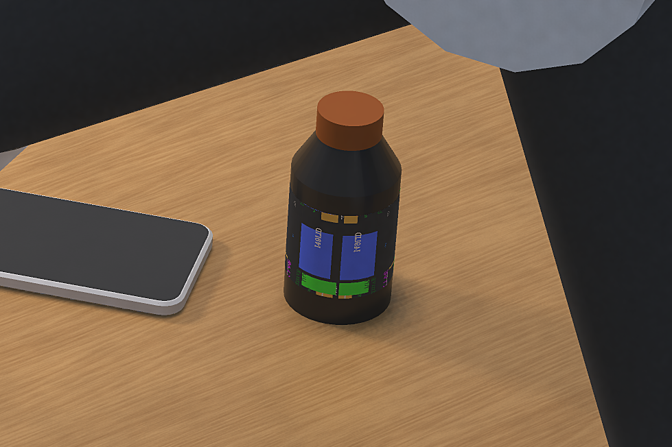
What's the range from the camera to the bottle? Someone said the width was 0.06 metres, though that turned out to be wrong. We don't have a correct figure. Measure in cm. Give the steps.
True size ≈ 5.0 cm
Opposite edges: (288, 203), (397, 211)
Size in the image = sqrt((397 - 288)^2 + (211 - 203)^2) = 109 px
Focal length ≈ 3180 px
Depth = focal length * true size / size in the image = 3180 * 5.0 / 109 = 145.9 cm
